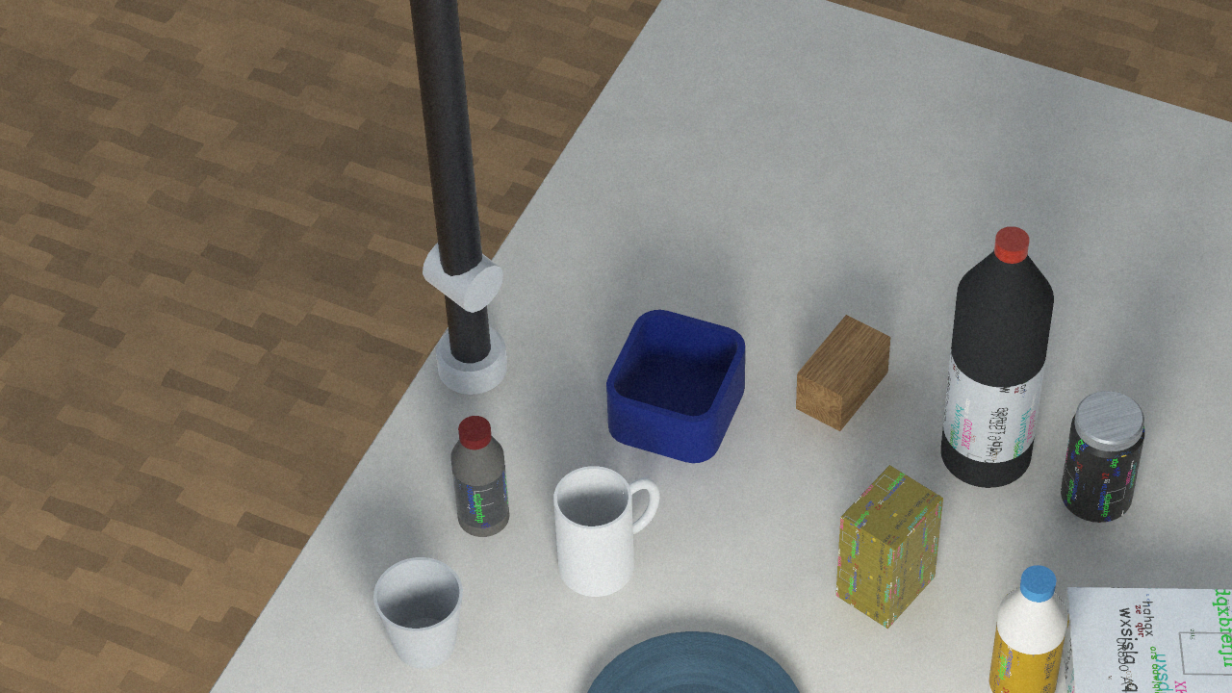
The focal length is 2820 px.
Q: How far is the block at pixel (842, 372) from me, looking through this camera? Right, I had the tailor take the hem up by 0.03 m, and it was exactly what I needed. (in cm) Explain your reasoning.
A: Physical span ~ 6.9 cm
Edge pixels: (816, 351), (869, 393)
Span in pixels = sqrt((869 - 816)**2 + (393 - 351)**2) = 68 px
Distance = focal length * physical span / span in pixels = 2820 * 6.9 / 68 = 286.1 cm
